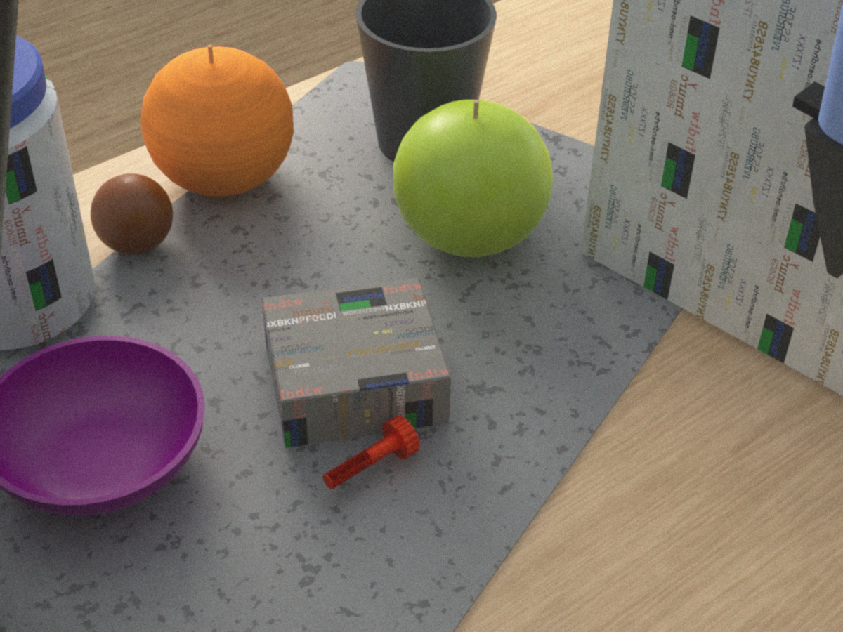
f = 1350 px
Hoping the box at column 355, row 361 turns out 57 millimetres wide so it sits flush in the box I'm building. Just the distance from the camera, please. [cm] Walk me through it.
Actual span ≈ 7.9 cm
Edge pixels: (271, 373), (440, 347)
Span in the image = √((440 − 271)² + (373 − 347)²) = 171 px
Depth = focal length × actual span ÷ span in the image = 1350 × 7.9 ÷ 171 = 62.4 cm
